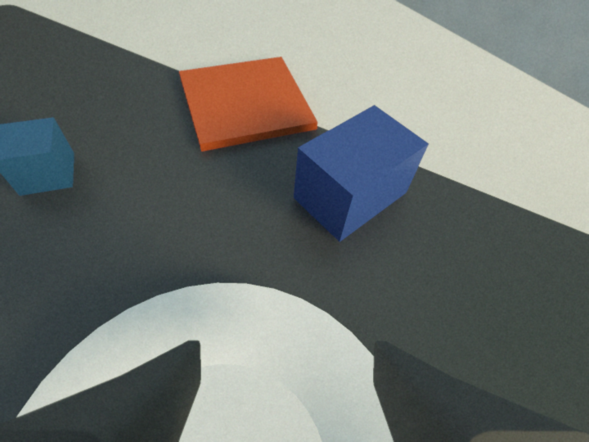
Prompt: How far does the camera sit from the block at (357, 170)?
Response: 0.19 metres

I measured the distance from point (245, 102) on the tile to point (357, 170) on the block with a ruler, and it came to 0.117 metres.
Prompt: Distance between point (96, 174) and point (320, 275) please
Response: 0.148 metres

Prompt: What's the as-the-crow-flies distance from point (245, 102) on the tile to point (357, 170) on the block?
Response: 0.117 metres

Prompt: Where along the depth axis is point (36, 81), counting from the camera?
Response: 0.278 metres

